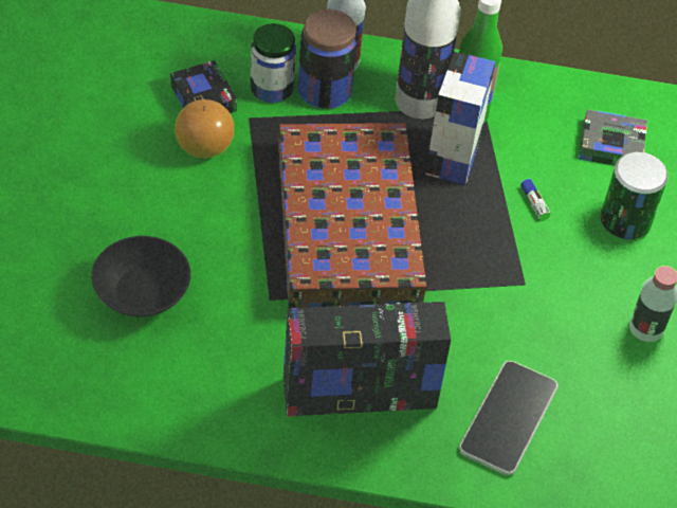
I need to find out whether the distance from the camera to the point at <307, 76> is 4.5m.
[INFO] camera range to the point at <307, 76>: 2.3m
